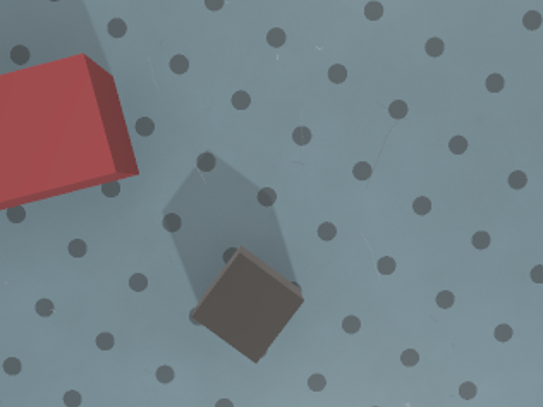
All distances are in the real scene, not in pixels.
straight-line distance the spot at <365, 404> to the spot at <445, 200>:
9.5 centimeters
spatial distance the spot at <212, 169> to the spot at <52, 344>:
10.2 centimeters
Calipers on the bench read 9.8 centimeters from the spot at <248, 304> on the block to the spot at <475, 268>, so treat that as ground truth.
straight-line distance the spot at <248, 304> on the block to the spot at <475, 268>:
9.8 centimeters
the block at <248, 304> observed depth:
24.4 centimeters
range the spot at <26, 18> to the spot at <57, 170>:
8.1 centimeters
